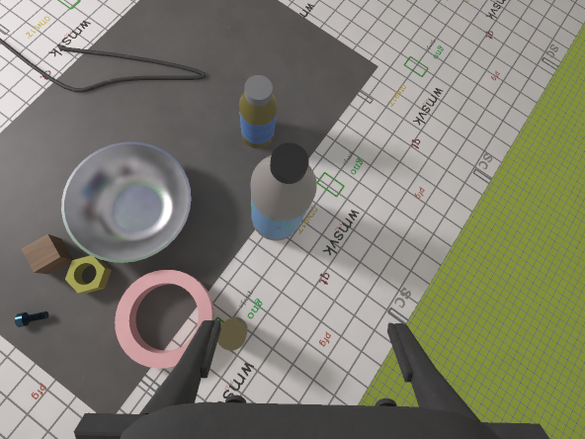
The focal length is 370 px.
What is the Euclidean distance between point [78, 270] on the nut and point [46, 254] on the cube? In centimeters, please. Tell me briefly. Estimated: 3.7 cm.
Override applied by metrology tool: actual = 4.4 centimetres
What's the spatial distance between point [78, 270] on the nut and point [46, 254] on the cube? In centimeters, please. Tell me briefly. I get 4.4 cm.
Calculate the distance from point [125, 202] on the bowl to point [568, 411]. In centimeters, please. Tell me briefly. It comes to 152.9 cm.
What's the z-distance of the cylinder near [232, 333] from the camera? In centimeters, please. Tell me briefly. That's 44 cm.
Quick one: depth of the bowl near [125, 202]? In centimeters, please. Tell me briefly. 53.8 cm from the camera.
